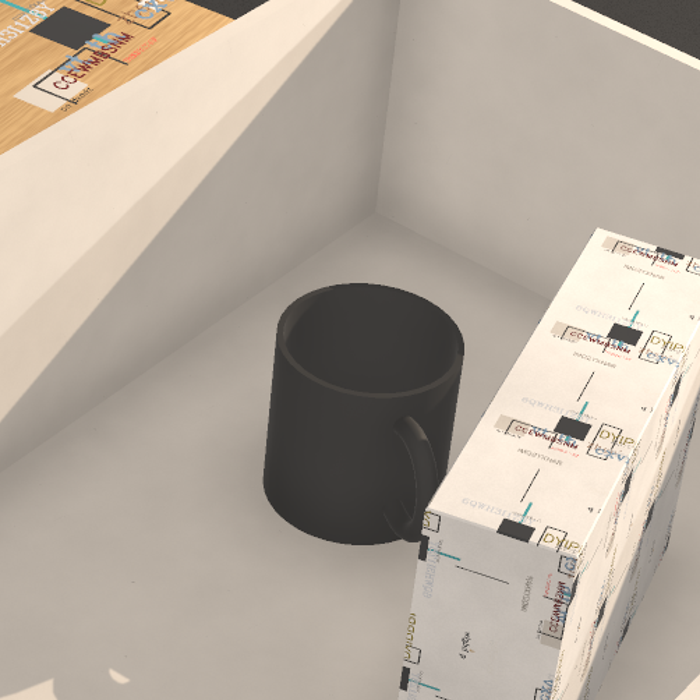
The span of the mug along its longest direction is 12 centimeters.
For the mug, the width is 8 centimeters.
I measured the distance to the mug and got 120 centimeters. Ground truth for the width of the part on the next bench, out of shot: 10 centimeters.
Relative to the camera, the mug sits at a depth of 120 centimeters.
